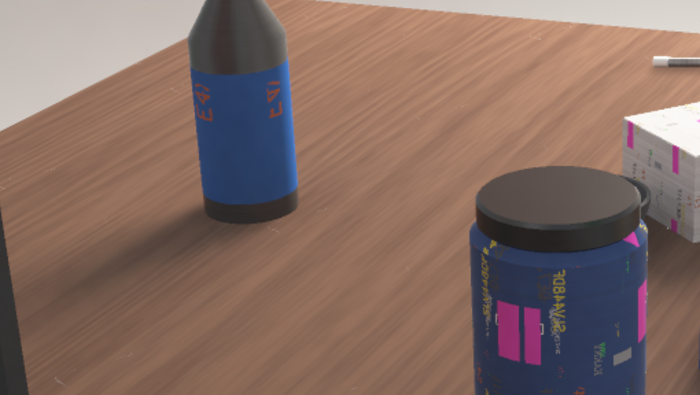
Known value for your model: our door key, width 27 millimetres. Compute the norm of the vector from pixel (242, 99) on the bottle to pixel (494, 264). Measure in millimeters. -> 394
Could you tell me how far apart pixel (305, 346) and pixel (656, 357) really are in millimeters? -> 209
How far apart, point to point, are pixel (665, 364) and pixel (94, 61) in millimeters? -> 3110
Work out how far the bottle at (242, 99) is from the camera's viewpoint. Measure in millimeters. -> 1148
